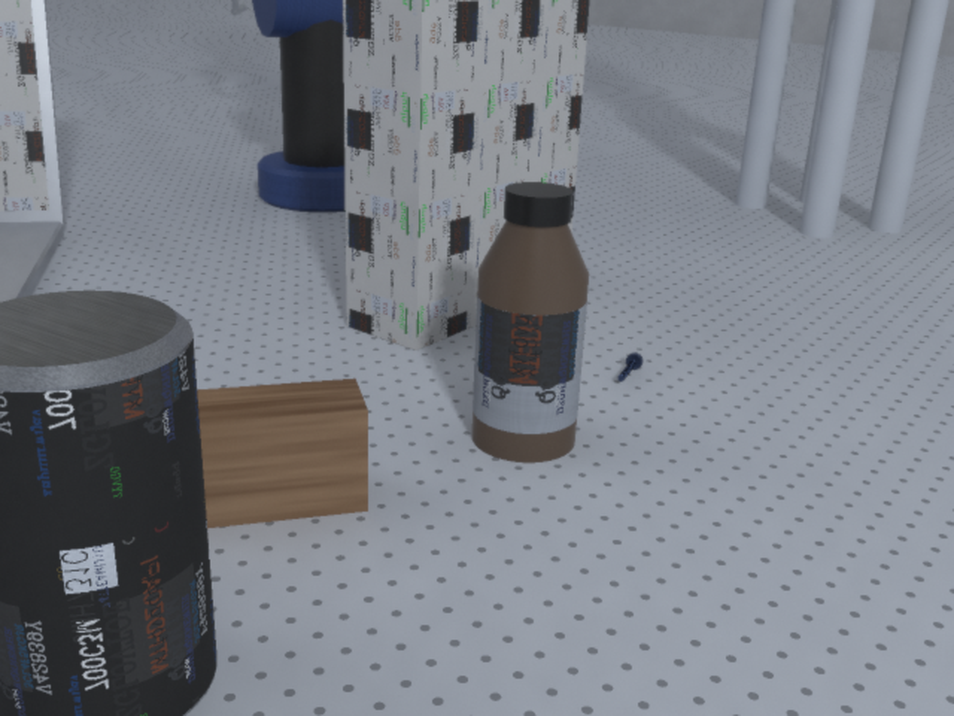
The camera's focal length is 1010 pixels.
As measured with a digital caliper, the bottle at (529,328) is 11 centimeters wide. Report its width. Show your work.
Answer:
Physical size = 11.0 cm (as stated)
Answer: 11.0 cm
